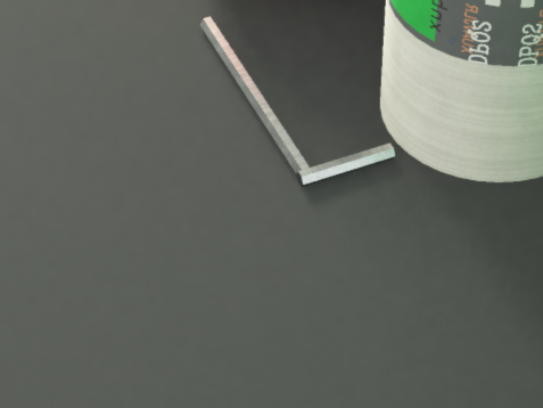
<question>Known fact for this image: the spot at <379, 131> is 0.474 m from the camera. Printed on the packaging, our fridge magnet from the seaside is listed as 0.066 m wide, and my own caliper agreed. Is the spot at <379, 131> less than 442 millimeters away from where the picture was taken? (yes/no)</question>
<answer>no</answer>
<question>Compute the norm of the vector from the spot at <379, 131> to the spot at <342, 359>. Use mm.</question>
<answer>approximately 81 millimeters</answer>
